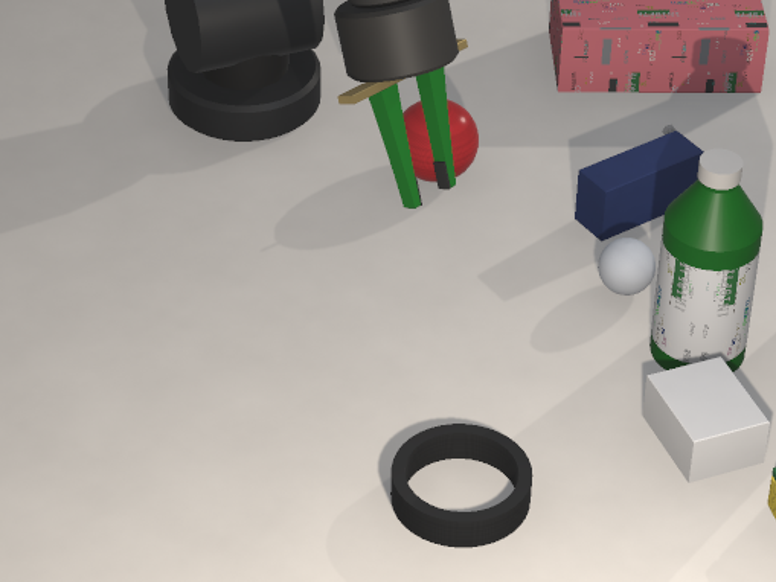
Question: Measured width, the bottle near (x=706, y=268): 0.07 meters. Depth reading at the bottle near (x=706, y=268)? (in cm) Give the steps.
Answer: Actual size = 7.0 cm (from the question)
Edge pixels: (661, 255), (756, 266)
Apparent size = sqrt((756 - 661)^2 + (266 - 255)^2) = 96 px
Focal length ≈ 2470 px
Distance from the camera = focal length * actual size / apparent size = 2470 * 7.0 / 96 = 180.1 cm
